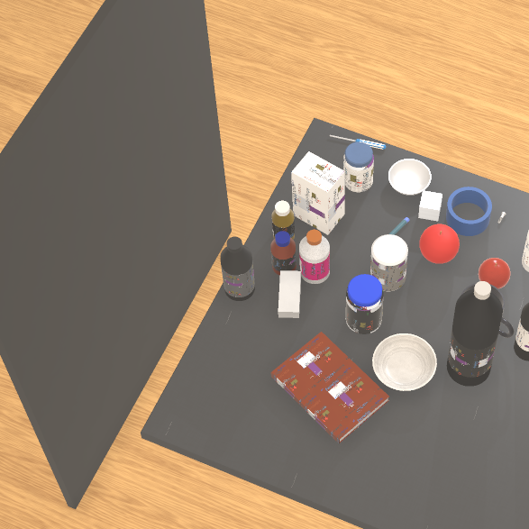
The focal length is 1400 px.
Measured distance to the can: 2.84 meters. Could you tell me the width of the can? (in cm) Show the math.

Distance = 284.0 cm (as stated)
Opposite edges: (370, 262), (406, 262)
Apparent span = 406 - 370 = 36 px
Real span = distance · apparent span / focal length = 284.0 · 36 / 1400 = 7.3 cm
